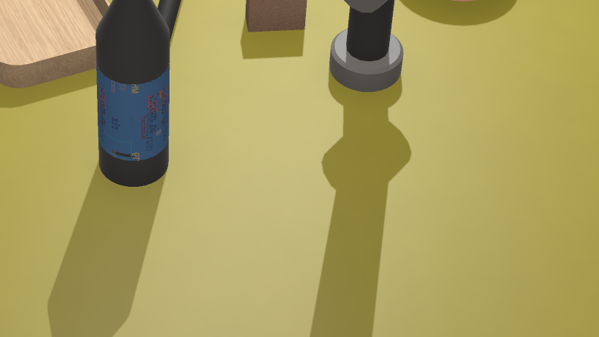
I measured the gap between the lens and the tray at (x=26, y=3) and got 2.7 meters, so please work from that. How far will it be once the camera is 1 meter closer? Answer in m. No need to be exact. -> It works out to 1.7 meters.
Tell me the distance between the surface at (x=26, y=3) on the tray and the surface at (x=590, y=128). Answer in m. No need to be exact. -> I get 0.8 meters.
